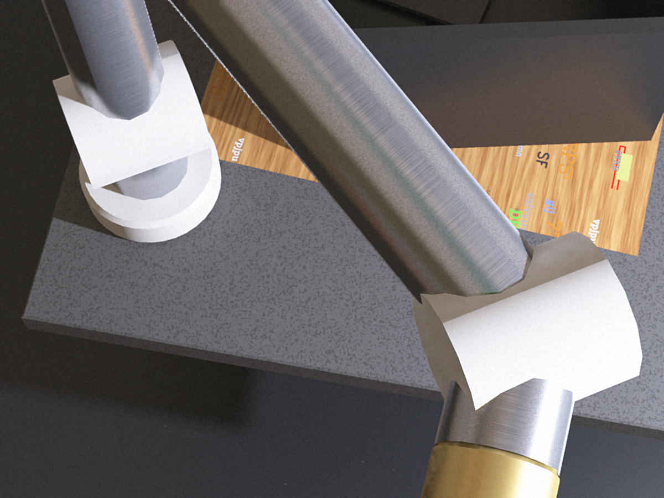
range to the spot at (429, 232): 68 cm.
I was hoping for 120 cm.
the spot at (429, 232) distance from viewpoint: 68 cm.
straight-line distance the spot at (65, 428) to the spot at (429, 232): 106 cm.
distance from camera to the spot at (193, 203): 105 cm.
